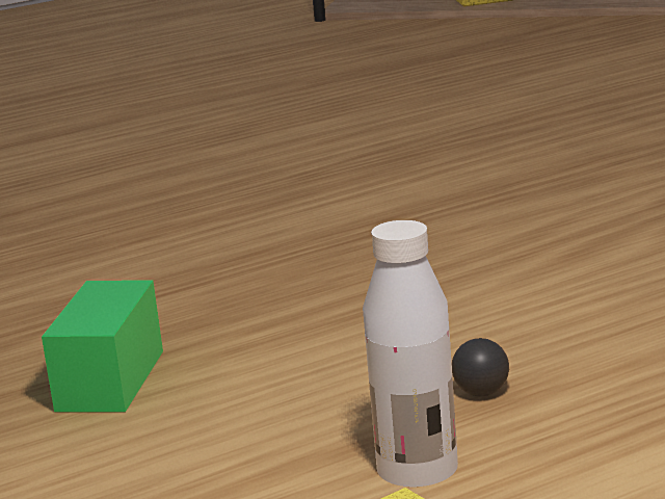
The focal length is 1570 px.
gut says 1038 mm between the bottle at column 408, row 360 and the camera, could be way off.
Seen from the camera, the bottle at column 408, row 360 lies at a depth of 852 mm.
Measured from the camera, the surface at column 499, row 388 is 967 mm away.
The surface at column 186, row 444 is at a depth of 952 mm.
